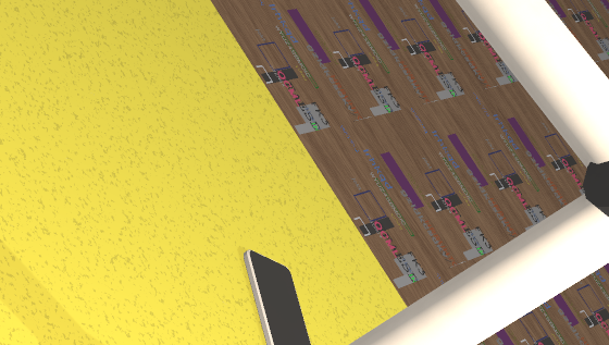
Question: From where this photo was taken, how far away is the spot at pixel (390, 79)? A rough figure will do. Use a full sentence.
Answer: The scene depth at the spot at pixel (390, 79) is 17 feet.

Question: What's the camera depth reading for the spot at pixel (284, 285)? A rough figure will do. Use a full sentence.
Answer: The distance from the camera to the spot at pixel (284, 285) is 9 feet.

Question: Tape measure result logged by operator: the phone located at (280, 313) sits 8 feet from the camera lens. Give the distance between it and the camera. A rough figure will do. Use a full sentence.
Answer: The z-distance from the camera to the phone located at (280, 313) is 8 feet.

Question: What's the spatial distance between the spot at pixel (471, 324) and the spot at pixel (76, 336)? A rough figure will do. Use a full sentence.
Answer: As the crow flies, the spot at pixel (471, 324) to the spot at pixel (76, 336) is 1 foot.

